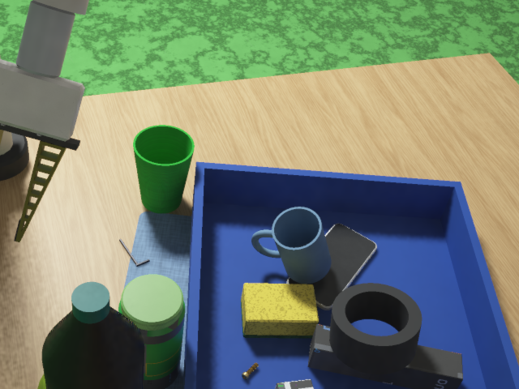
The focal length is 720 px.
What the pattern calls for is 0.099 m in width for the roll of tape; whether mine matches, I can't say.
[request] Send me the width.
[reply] Around 0.103 m, I'd say.
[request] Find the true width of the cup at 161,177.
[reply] roughly 0.075 m
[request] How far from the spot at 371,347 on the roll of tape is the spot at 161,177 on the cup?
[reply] I get 0.375 m.
